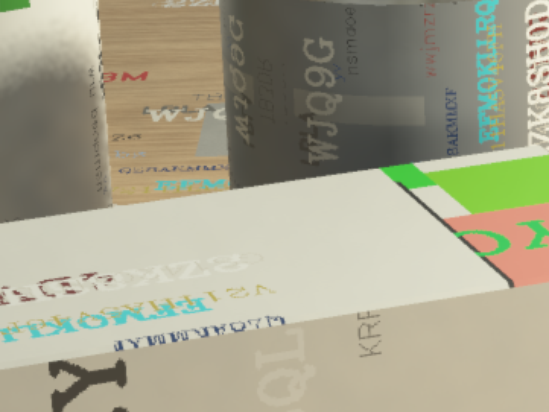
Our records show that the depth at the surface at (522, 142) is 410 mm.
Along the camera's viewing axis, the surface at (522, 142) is 410 mm out.
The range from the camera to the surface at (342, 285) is 356 mm.
